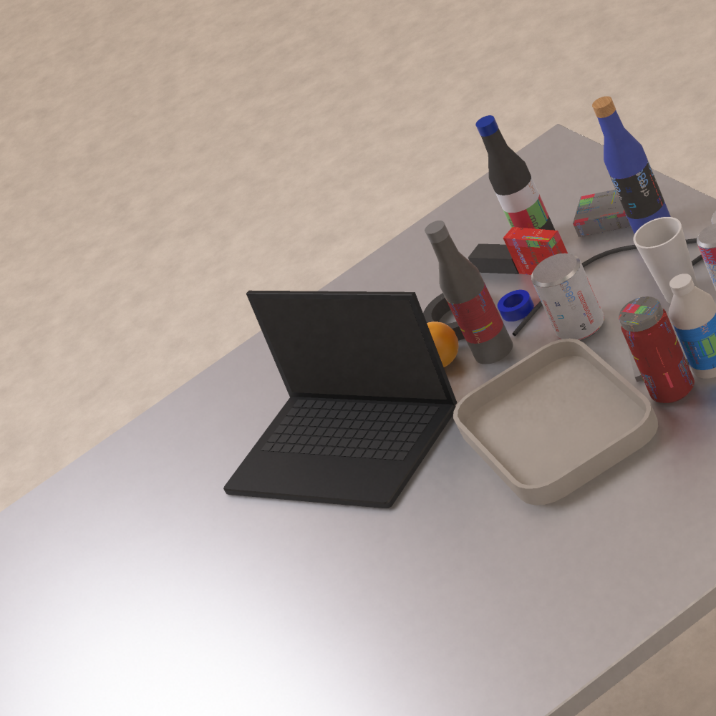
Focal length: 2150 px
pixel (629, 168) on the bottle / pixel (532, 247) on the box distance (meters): 0.19
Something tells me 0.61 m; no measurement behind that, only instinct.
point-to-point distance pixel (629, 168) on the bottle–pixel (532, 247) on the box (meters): 0.19
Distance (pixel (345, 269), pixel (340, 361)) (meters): 1.81
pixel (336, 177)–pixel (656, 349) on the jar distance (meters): 2.55
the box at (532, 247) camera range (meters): 3.21
